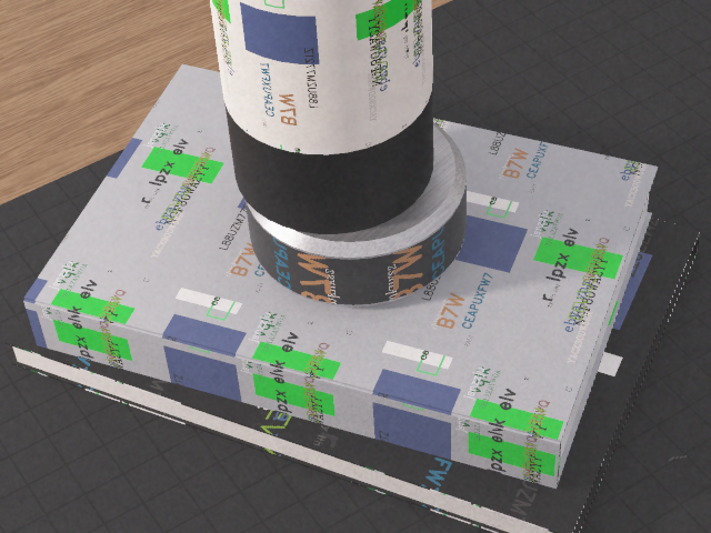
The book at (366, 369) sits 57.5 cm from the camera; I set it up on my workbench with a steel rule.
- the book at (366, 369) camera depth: 57.5 cm
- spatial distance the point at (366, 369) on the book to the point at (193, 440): 7.9 cm
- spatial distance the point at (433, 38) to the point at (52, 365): 25.6 cm
